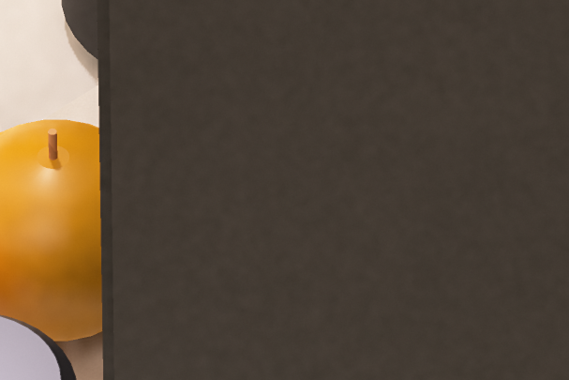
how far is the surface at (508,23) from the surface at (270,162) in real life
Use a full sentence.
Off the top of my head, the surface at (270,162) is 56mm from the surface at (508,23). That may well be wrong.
Taking depth into account, the surface at (270,162) and the surface at (508,23) are 71mm apart.
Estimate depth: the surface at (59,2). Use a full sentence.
Measured from the camera, the surface at (59,2) is 1170mm away.
